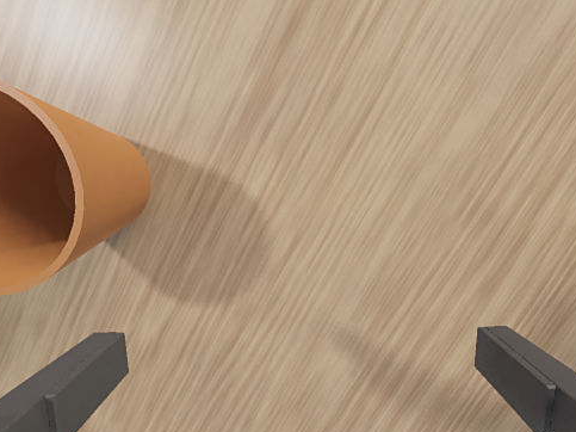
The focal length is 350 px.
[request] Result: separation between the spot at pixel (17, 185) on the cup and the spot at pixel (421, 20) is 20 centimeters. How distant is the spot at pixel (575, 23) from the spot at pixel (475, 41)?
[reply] 4.7 centimeters
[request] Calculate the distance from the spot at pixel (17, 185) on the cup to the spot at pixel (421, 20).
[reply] 20 centimeters
